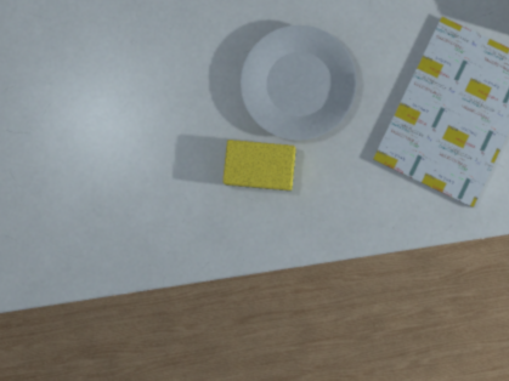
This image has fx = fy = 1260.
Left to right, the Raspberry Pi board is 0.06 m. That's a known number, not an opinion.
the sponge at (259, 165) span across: 0.07 m
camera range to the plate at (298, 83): 1.91 m
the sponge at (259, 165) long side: 0.1 m
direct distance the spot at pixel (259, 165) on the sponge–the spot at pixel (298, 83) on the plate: 0.14 m
